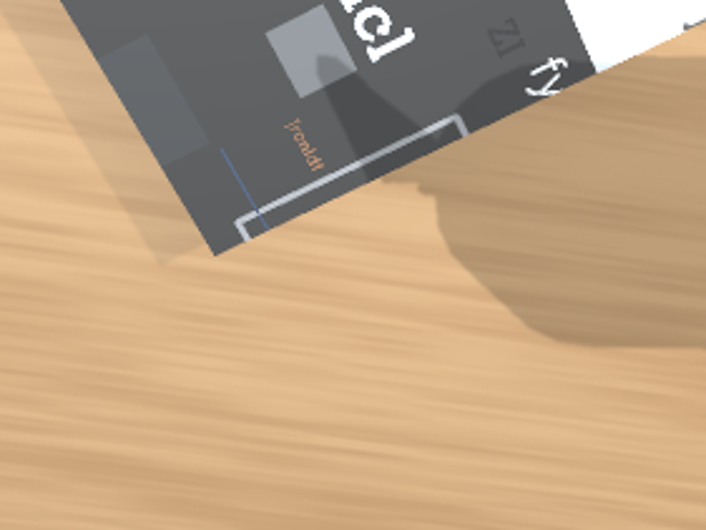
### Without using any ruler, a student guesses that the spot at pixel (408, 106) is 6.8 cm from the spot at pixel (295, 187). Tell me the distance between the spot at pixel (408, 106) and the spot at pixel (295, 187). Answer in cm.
4.2 cm

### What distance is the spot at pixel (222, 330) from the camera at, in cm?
41 cm

